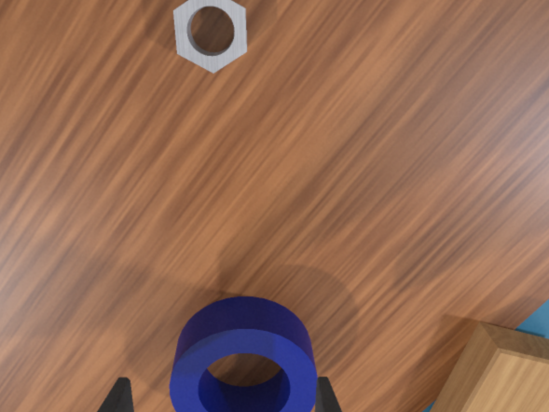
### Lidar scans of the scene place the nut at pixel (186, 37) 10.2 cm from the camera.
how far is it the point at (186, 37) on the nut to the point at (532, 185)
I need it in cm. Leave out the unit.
9.4

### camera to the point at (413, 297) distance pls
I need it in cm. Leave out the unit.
14

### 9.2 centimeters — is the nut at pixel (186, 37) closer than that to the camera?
no

